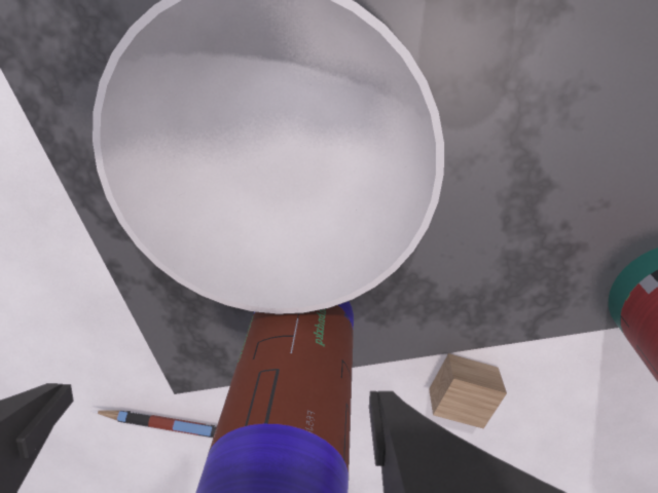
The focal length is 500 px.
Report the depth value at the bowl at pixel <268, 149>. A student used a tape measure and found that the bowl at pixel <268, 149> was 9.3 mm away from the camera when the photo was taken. Roughly 235 mm. The 9.3 mm figure must have the wrong number or unit.
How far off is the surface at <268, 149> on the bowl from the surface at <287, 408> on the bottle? 116 mm
